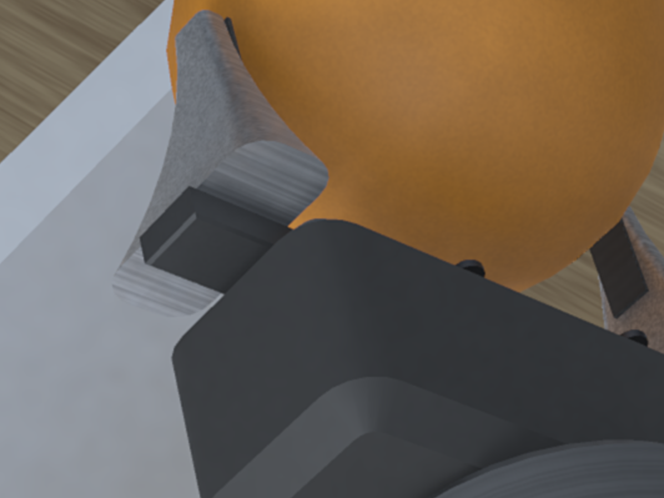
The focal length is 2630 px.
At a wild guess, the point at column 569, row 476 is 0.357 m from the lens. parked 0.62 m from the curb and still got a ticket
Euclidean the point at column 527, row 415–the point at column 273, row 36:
0.078 m.
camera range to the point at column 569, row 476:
0.339 m.
